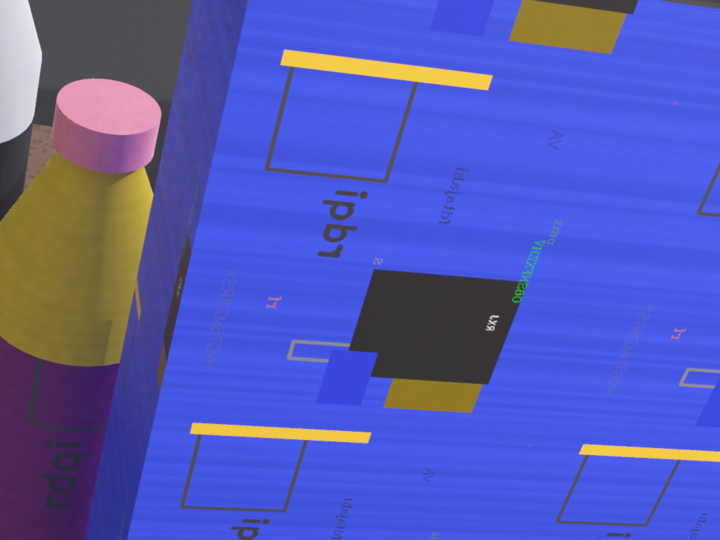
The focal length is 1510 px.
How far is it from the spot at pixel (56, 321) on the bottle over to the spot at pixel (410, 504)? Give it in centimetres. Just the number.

12.3

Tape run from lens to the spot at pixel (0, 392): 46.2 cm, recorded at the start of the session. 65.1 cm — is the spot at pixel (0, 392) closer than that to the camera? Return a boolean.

True

